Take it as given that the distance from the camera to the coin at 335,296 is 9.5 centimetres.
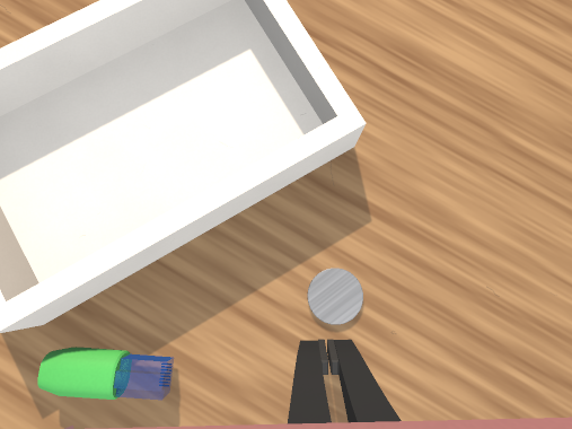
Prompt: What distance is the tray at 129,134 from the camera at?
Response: 10.3 centimetres

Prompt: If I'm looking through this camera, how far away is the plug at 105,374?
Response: 8.4 centimetres

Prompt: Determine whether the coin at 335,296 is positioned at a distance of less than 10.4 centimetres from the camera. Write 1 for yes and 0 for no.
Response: 1

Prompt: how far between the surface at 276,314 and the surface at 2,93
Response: 9.7 centimetres

